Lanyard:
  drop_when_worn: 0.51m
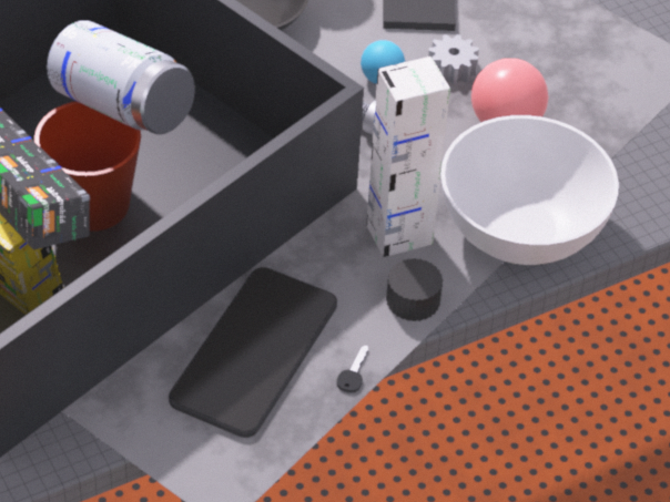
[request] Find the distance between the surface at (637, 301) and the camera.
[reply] 2.66m
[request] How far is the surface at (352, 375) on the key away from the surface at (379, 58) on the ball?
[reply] 0.33m
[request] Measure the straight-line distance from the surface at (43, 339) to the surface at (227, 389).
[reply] 0.16m
